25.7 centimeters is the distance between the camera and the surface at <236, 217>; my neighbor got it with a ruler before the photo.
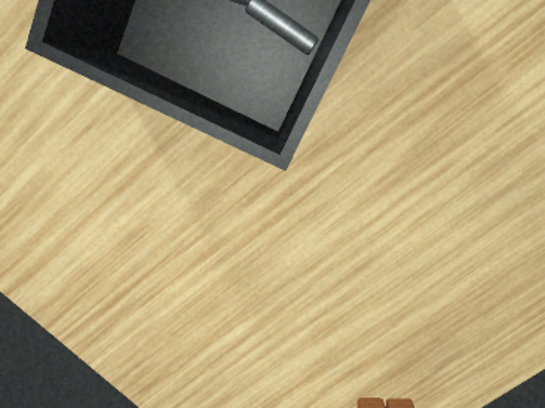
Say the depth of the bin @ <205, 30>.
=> About 22.1 centimeters
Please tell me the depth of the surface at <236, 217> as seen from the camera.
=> 25.7 centimeters
